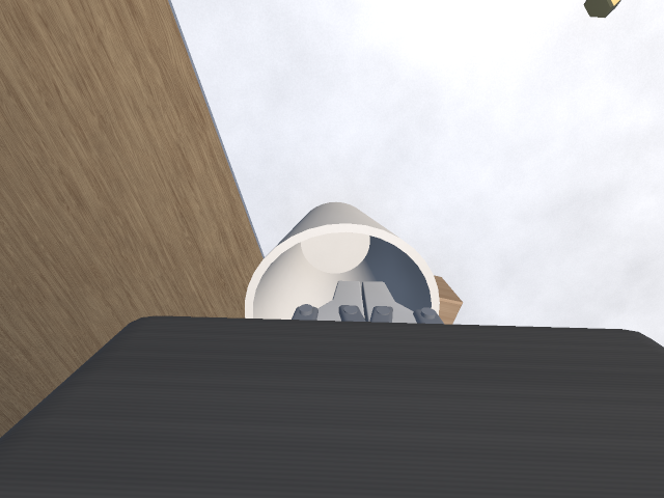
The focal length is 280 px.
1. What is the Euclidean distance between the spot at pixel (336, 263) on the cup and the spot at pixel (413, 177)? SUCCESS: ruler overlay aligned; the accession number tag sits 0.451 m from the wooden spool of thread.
0.072 m.
